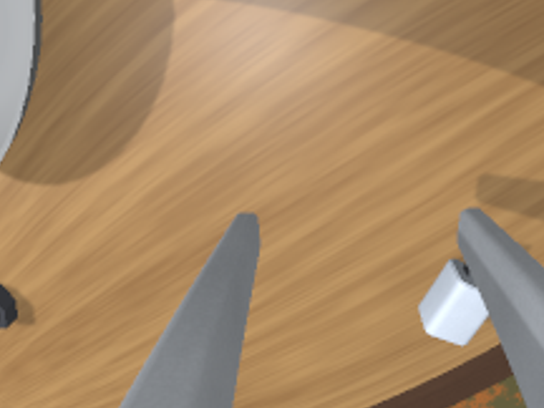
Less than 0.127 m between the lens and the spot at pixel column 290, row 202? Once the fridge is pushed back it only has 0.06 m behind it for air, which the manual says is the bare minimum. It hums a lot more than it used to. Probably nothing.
nope
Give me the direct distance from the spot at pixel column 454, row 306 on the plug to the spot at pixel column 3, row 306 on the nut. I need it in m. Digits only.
0.252
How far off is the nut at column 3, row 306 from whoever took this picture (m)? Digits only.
0.232
